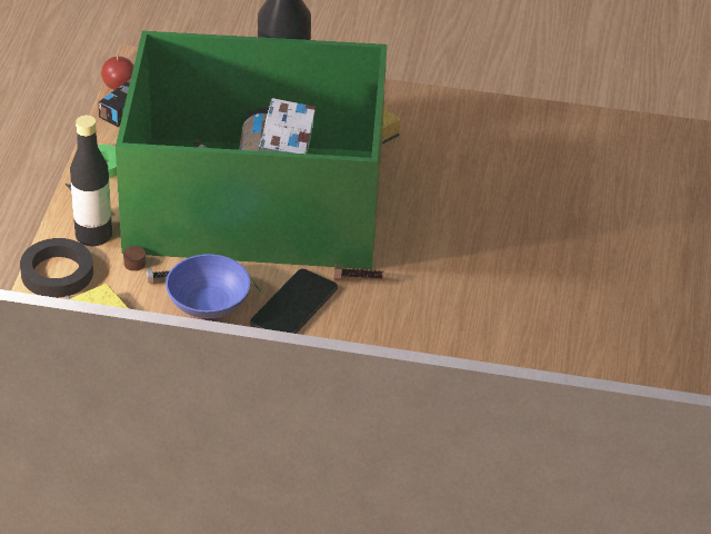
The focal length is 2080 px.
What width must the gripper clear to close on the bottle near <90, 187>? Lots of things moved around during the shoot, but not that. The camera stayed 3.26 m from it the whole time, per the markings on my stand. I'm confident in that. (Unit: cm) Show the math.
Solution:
Depth ~ 326.0 cm (your figure)
Opposite edges: (72, 182), (108, 179)
Span in the image = sqrt((108 - 72)**2 + (182 - 179)**2) = 36 px
True span = depth * span in the image / focal length = 326.0 * 36 / 2080 = 5.6 cm
